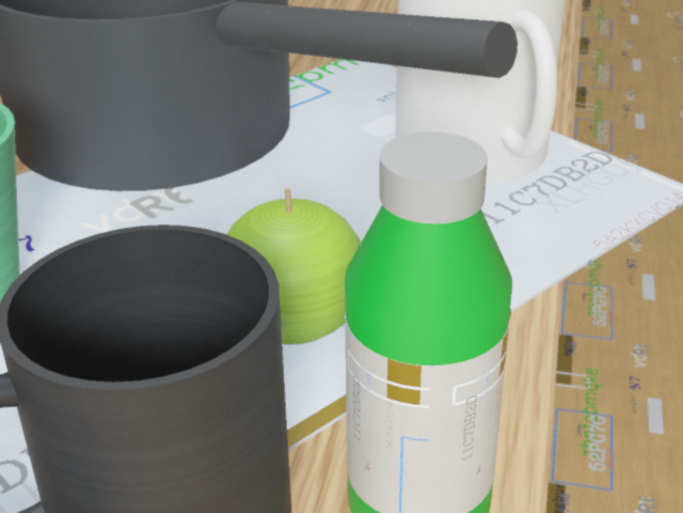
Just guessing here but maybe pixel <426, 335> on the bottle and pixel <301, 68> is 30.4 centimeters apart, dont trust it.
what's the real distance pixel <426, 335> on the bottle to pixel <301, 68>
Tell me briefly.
Taking depth into account, pixel <426, 335> on the bottle and pixel <301, 68> are 42.2 centimeters apart.
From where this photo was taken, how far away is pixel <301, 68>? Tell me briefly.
Pixel <301, 68> has a depth from the camera of 67.4 centimeters.
